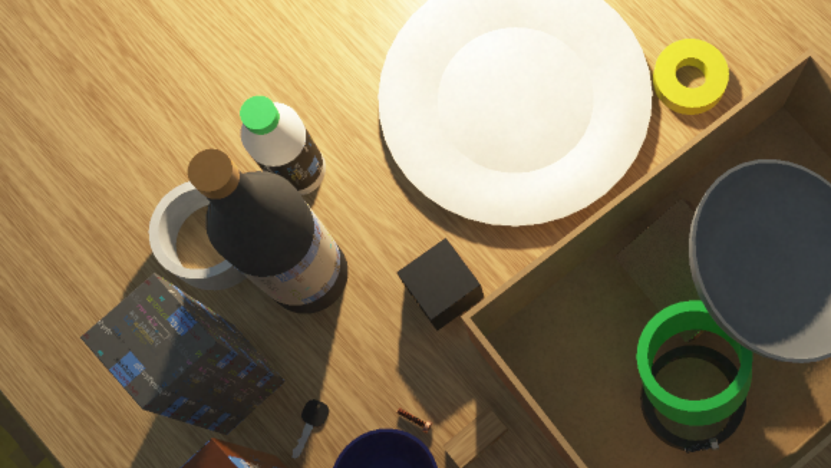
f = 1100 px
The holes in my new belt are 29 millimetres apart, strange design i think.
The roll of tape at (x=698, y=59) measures 71 millimetres across.
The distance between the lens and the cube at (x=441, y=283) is 963 millimetres.
